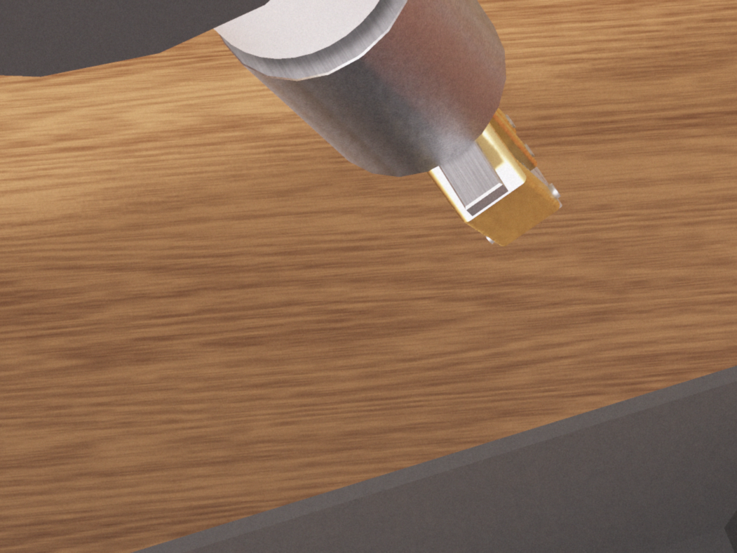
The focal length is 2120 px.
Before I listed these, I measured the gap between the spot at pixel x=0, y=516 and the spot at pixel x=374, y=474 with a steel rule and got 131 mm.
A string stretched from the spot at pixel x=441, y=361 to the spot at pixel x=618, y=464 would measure 154 mm.
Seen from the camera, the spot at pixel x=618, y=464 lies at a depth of 618 mm.
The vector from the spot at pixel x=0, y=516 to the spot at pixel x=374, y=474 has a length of 131 mm.
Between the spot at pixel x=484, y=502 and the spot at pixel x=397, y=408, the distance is 151 mm.
